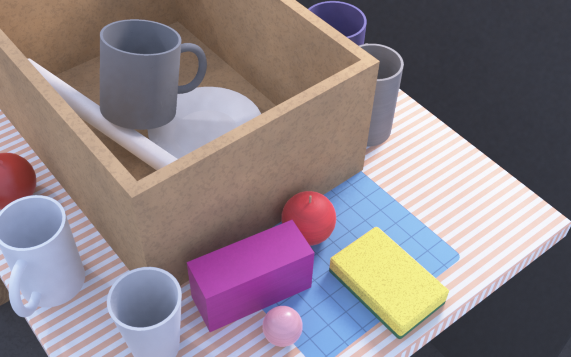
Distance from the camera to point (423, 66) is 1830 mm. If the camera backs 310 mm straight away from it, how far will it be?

2140 mm

